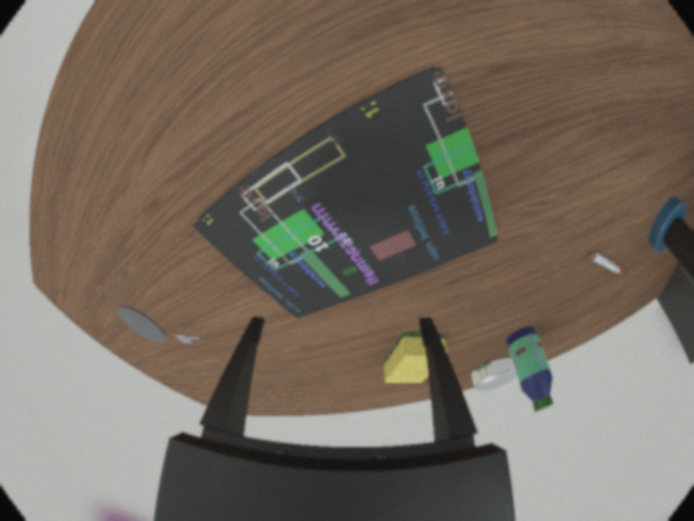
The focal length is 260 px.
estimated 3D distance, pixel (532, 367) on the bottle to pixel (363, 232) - 11.8 inches
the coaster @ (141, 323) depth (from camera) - 12.8 inches
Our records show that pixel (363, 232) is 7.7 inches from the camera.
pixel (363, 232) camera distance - 7.7 inches
